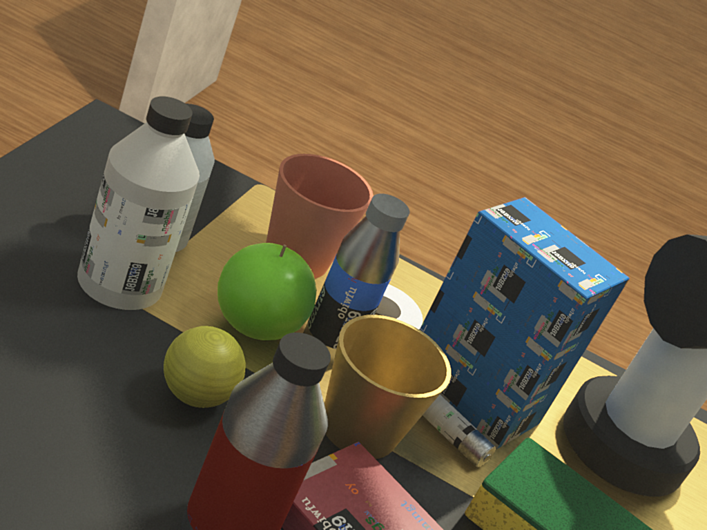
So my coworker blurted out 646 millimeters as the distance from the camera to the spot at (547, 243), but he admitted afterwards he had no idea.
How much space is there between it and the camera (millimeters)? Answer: 813
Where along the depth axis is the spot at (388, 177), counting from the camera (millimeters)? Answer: 2508
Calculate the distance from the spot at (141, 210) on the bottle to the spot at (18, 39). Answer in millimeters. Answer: 1796
